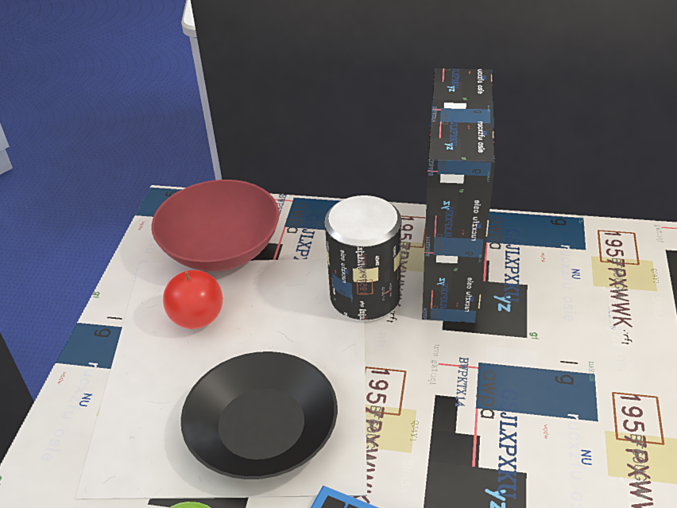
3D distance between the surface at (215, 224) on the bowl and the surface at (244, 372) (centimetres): 23.6
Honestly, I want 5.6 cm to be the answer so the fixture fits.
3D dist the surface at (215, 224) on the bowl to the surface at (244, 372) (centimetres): 23.6
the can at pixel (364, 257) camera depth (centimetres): 77.2
